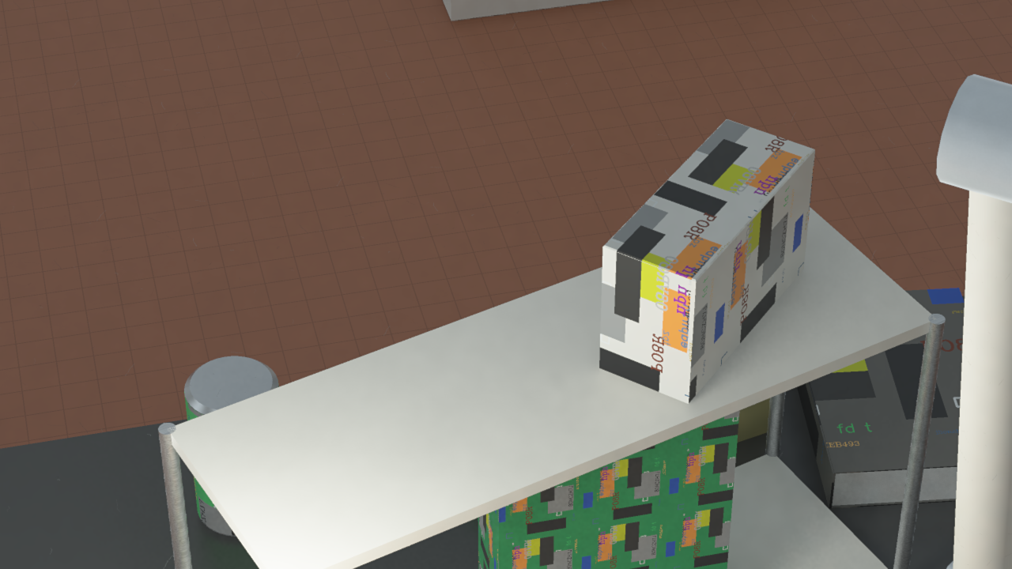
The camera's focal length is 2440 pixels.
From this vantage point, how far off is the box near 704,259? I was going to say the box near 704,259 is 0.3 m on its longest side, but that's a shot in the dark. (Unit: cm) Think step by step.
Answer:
True size ≈ 18.9 cm
Edge pixels: (606, 370), (800, 144)
Size in pixels = √((800 - 606)² + (370 - 144)²) = 298 px
Distance from the camera = focal length · true size / size in pixels = 2440 · 18.9 / 298 = 154.8 cm
